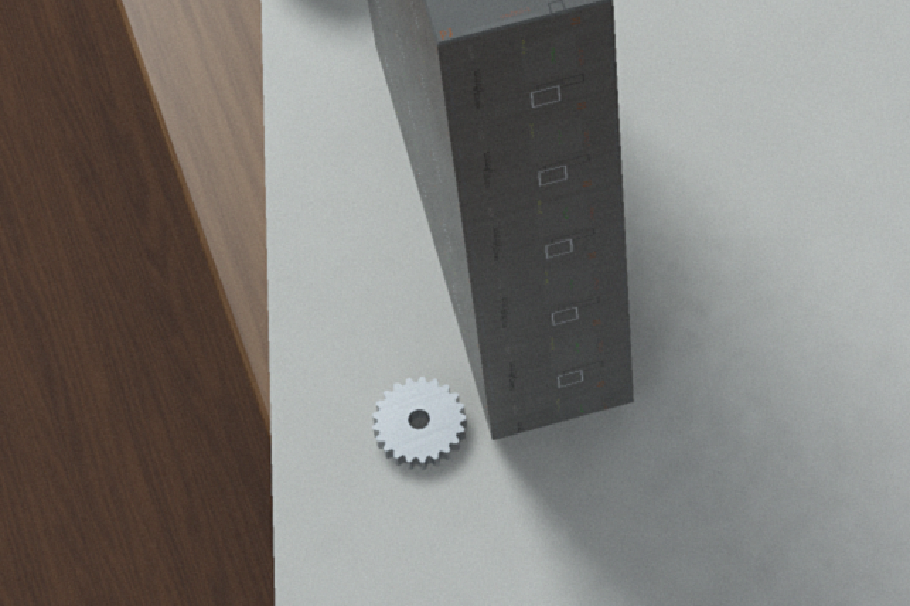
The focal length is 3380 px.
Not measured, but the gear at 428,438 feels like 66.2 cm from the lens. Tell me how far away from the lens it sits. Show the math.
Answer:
True size ≈ 3.5 cm
Edges: (374, 423), (466, 423)
Apparent size = 466 - 374 = 92 px
Depth = focal length × true size / apparent size = 3380 × 3.5 / 92 = 128.6 cm
